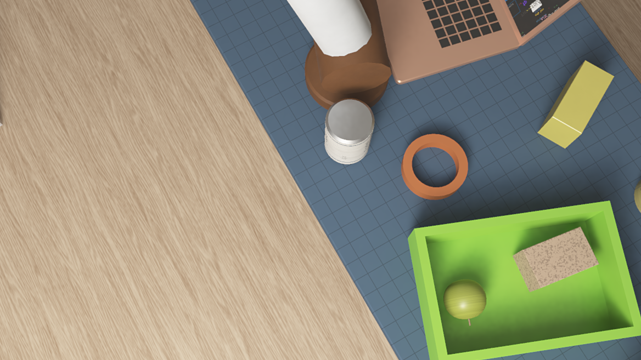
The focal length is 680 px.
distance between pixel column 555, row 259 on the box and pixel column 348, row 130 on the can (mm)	364
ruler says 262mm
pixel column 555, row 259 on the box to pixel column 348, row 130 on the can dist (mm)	262
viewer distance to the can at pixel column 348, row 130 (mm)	730
